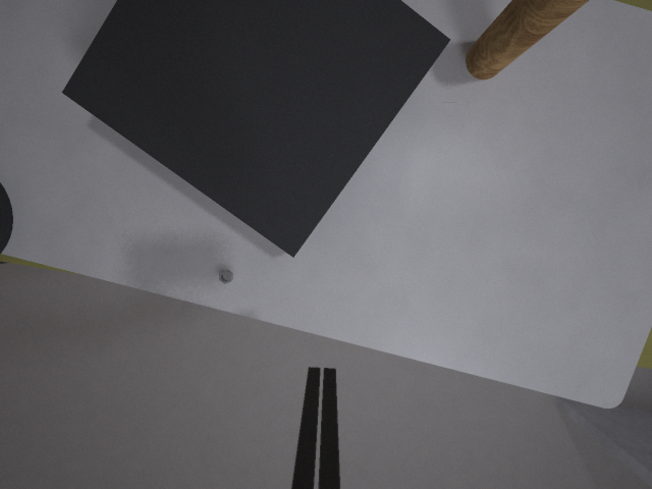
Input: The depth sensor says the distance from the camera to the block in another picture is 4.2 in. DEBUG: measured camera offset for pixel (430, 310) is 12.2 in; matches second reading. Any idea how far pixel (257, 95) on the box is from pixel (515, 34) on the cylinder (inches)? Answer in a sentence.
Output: From pixel (257, 95) on the box to pixel (515, 34) on the cylinder it is 7.3 in.
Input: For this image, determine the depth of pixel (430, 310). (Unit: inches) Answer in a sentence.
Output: The distance from the camera to pixel (430, 310) is 12.2 in.
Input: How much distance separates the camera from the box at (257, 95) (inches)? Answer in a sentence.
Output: The camera sees the box at (257, 95) at a depth of 8.7 in.
